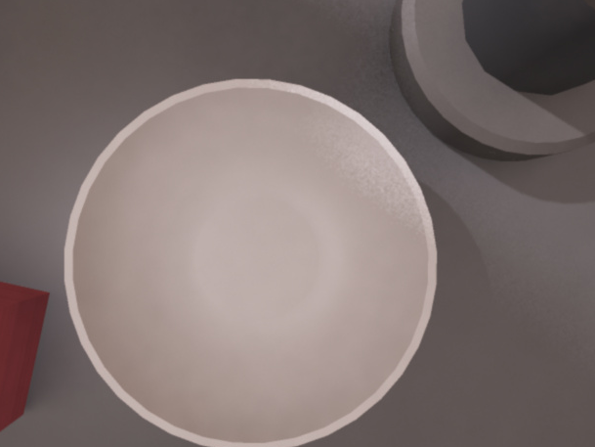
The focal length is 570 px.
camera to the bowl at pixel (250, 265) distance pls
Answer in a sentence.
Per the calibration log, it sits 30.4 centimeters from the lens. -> That's 30.4 centimeters.
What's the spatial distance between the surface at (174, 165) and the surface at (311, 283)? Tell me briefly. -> Straight line: 9.4 centimeters.
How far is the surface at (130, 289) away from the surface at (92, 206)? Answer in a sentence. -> It comes to 4.9 centimeters.
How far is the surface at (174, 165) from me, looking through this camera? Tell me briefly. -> Depth: 28.9 centimeters.
